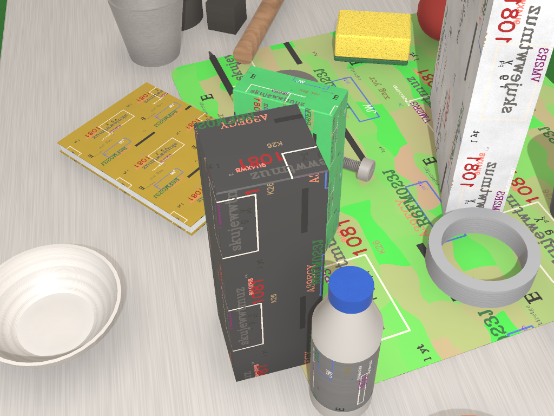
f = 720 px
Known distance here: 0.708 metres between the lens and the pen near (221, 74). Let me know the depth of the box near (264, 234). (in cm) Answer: ~38.5 cm
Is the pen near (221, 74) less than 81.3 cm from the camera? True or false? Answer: true
